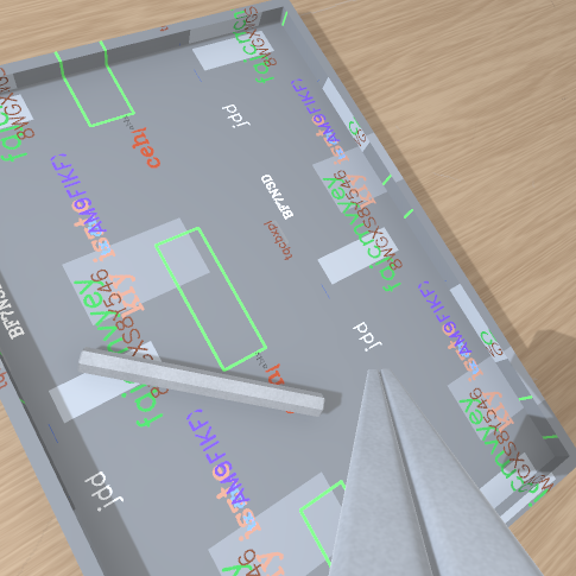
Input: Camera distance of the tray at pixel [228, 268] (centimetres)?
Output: 20.9 cm
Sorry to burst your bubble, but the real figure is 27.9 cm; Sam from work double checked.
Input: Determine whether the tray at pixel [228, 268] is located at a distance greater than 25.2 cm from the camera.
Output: yes
